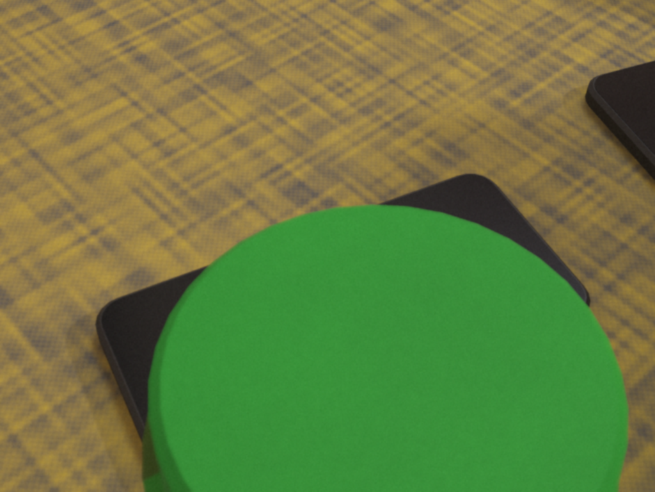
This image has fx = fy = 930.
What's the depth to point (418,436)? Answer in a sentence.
It's about 5.4 inches away.

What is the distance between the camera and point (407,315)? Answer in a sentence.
The depth is 5.9 inches.

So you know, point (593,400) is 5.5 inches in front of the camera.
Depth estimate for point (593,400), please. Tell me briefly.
Based on your figure, 5.5 inches.

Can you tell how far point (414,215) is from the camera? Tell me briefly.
Depth: 6.4 inches.

